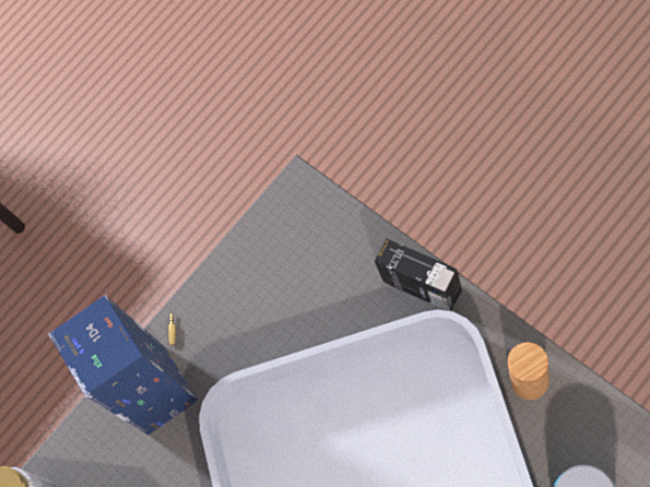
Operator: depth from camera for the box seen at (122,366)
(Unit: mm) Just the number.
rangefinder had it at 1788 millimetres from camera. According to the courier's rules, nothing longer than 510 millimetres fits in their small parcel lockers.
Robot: 1788
